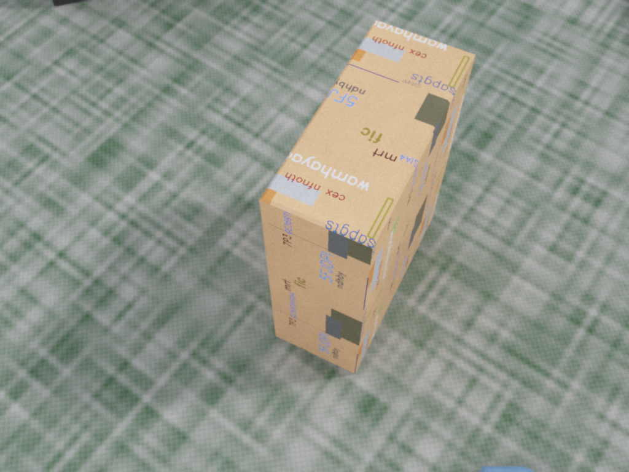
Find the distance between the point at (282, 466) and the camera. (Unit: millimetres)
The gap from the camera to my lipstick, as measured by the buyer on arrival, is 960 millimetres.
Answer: 233 millimetres
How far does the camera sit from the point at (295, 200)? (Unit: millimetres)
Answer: 179 millimetres
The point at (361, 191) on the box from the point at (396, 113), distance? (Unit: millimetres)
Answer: 27 millimetres
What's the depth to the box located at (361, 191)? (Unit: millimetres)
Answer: 181 millimetres
